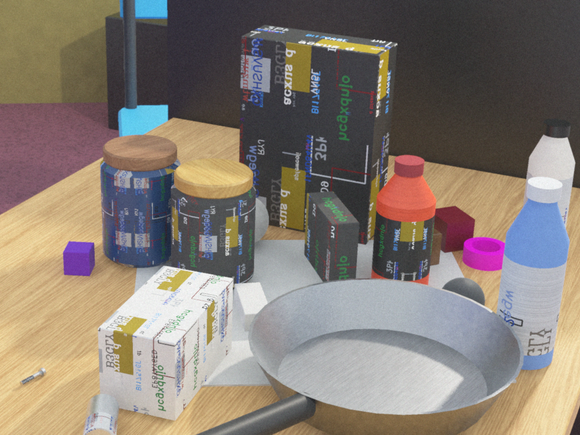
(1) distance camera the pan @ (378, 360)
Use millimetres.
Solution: 1026 millimetres
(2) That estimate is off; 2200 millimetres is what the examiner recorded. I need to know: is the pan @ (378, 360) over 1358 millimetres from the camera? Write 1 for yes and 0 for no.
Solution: 1
